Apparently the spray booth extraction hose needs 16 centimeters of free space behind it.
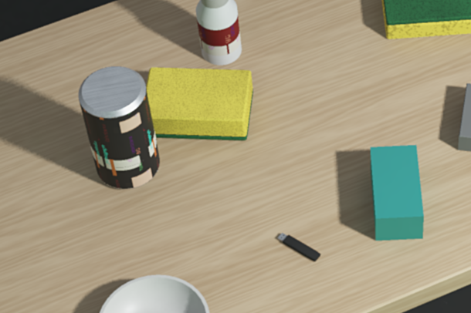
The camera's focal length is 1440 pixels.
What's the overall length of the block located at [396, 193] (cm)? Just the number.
10

